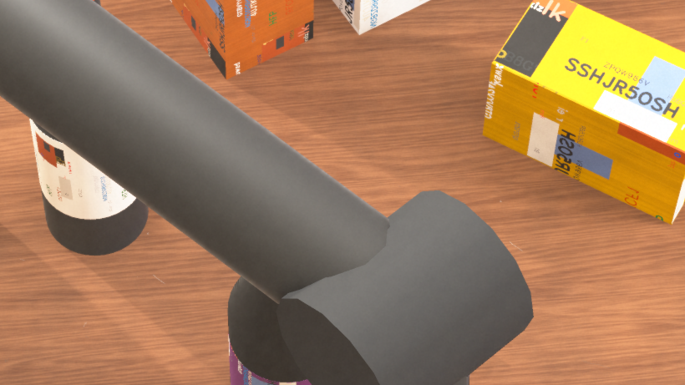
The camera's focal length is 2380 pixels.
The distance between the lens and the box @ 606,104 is 4.4 feet.
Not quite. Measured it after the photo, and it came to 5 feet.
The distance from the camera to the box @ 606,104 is 5 feet.
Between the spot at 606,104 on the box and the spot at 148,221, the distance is 1 foot.
